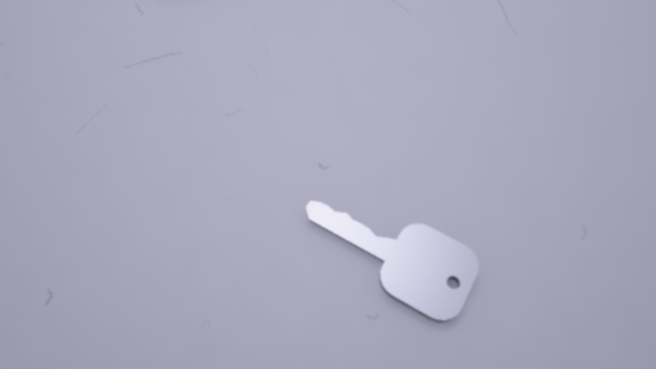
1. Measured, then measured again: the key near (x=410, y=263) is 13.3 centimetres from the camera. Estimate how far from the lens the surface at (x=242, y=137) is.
Roughly 15.4 centimetres
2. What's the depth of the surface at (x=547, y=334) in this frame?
Roughly 12.8 centimetres
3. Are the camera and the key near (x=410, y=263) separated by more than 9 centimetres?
Yes
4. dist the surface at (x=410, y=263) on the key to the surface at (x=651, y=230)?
Roughly 7.1 centimetres
